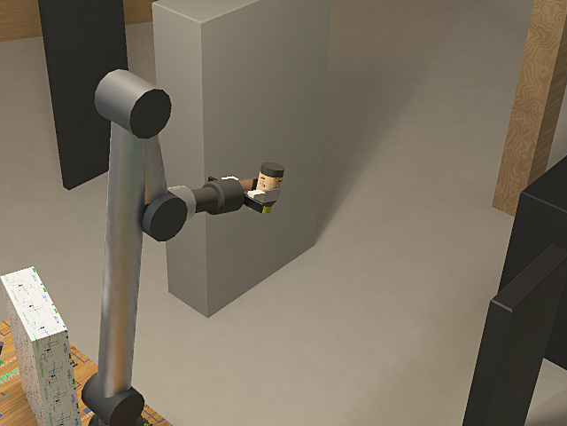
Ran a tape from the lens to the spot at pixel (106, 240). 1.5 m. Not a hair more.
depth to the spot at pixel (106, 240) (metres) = 1.5
